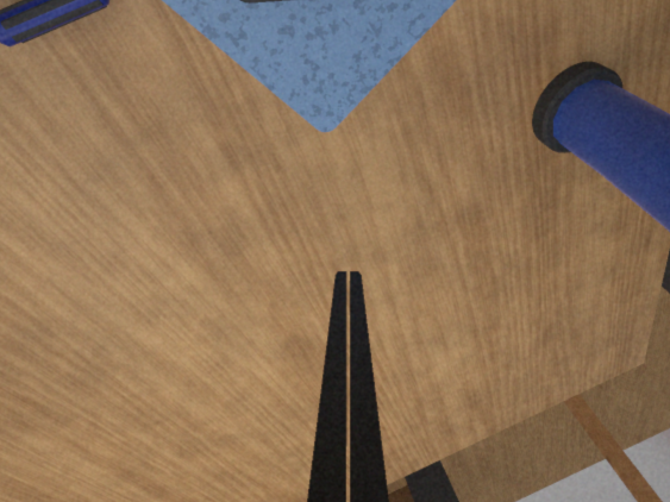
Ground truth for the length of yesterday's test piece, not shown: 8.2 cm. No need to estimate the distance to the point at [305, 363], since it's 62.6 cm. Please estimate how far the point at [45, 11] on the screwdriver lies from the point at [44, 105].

roughly 7.4 cm

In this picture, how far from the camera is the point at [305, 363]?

62.6 cm

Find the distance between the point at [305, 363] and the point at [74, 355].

roughly 26.4 cm

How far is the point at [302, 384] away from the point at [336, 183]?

roughly 31.7 cm

